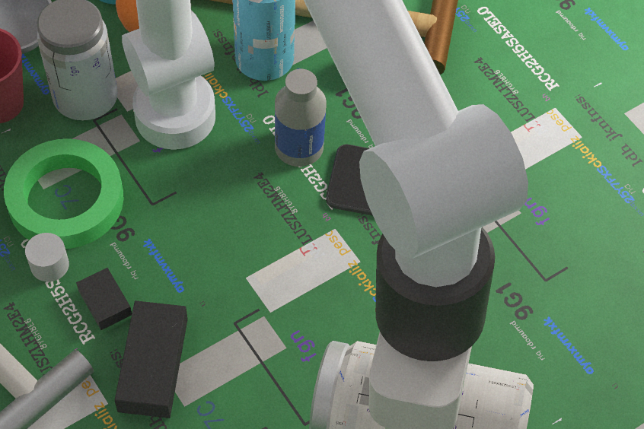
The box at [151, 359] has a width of 2 inches.
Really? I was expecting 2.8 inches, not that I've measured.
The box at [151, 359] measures 2 inches across.
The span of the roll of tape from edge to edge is 4.4 inches.
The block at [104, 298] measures 1.3 inches across.
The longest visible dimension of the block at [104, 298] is 2 inches.
